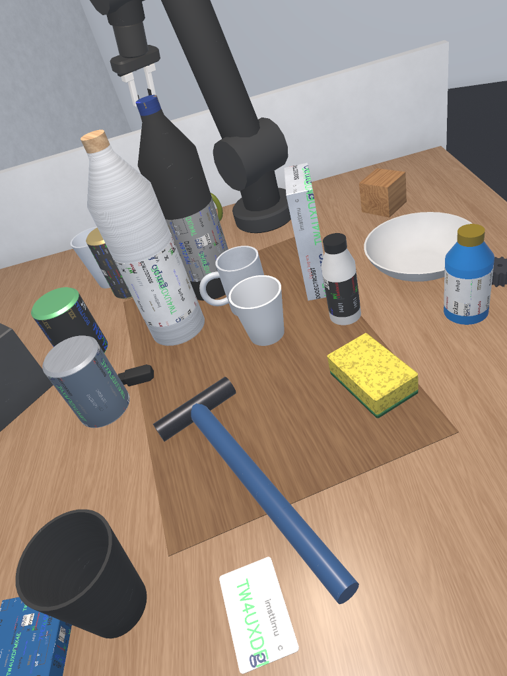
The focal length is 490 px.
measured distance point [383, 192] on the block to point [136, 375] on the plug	52.3 cm.
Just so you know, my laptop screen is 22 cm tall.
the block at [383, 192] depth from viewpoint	85.4 cm.
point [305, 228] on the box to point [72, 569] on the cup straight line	49.1 cm.
